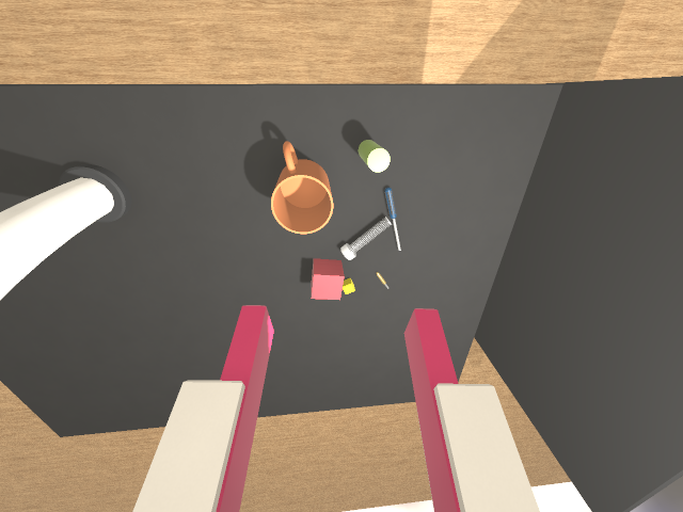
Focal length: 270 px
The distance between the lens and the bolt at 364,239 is 0.504m.
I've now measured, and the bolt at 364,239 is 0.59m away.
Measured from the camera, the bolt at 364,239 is 0.59m away.
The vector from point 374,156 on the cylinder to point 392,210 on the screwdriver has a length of 0.165m.
